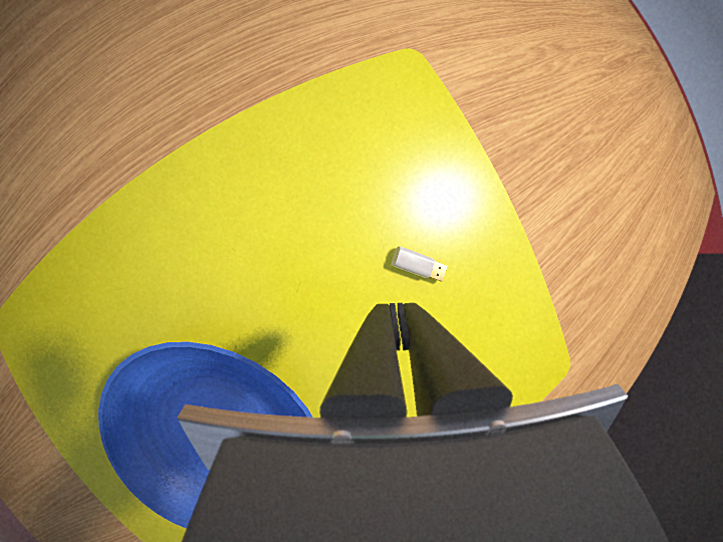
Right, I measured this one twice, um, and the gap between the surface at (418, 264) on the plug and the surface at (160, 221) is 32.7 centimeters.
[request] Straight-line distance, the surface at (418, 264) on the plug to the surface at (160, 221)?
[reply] 32.7 centimeters
